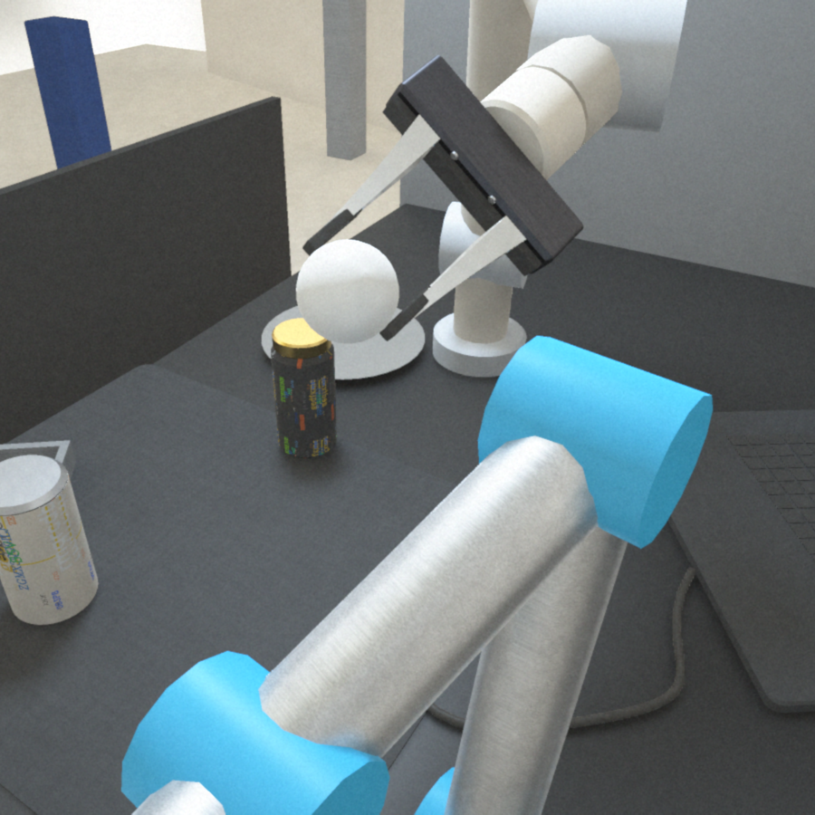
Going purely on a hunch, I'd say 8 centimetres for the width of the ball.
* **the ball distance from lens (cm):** 40.3
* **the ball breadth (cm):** 5.5
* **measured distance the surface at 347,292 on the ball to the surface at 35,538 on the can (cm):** 31.3
